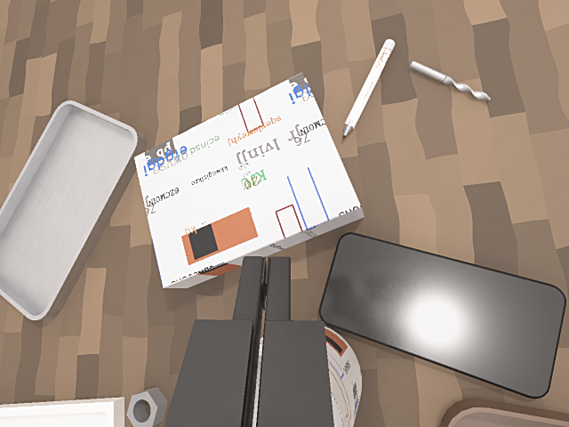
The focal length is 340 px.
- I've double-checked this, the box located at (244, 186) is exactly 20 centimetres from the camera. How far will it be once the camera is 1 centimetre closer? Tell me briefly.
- That comes to 19 centimetres.
